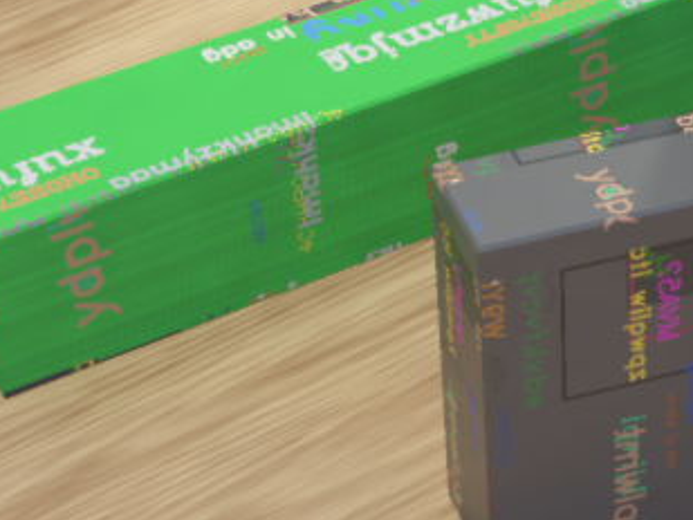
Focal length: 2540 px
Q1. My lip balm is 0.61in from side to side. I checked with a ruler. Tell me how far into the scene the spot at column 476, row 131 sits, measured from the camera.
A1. 23in

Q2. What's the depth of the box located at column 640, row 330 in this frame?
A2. 18.6in

